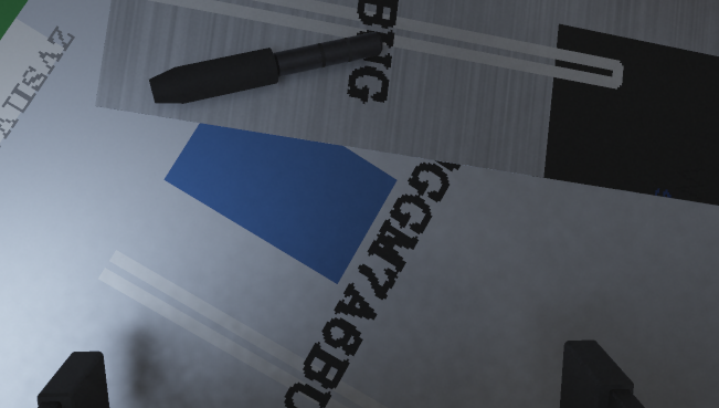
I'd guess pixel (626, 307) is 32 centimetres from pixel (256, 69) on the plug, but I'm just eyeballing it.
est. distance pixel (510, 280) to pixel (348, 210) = 5.1 centimetres
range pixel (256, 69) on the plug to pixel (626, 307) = 12.7 centimetres
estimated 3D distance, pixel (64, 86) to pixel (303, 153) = 6.3 centimetres
